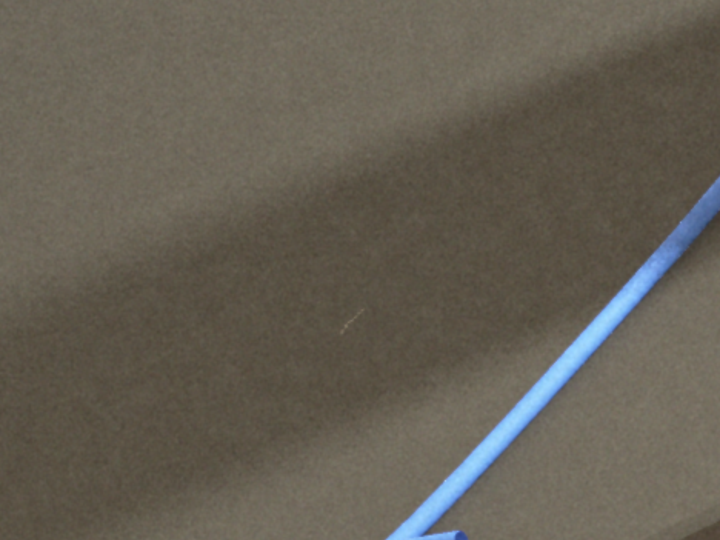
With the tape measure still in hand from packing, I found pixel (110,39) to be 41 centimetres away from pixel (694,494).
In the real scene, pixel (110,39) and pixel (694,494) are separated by 41 centimetres, point to point.
